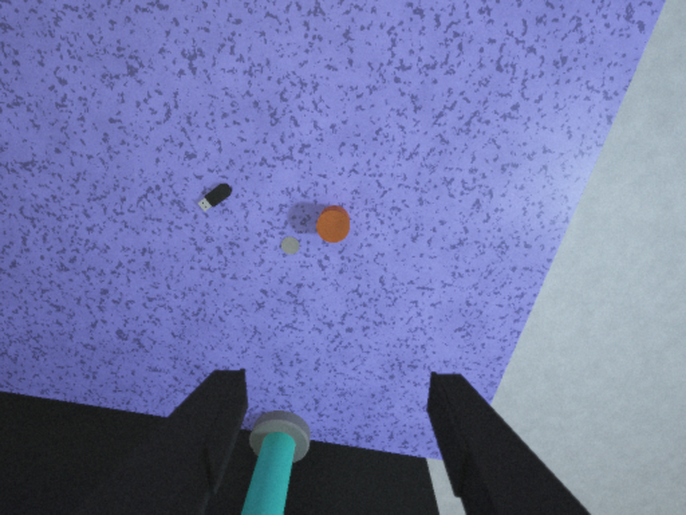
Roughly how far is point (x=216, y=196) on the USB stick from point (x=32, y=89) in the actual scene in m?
Somewhere around 0.216 m.
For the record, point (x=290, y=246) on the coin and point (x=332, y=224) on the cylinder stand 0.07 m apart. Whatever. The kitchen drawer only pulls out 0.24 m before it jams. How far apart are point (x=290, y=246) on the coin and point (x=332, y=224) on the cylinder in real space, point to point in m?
Based on your figure, 0.07 m.
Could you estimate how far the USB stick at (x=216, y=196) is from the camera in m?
0.36 m from the camera.
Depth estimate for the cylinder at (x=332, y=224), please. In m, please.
It's 0.344 m away.
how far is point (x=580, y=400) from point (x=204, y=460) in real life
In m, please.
1.98 m
